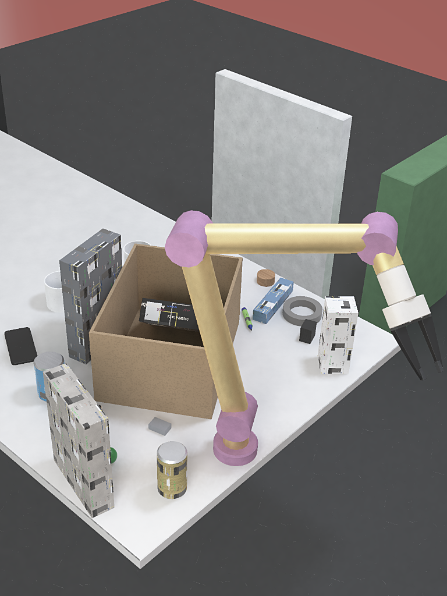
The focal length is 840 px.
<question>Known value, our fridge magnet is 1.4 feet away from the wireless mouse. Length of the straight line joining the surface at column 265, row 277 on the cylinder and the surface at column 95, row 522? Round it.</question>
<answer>3 feet</answer>
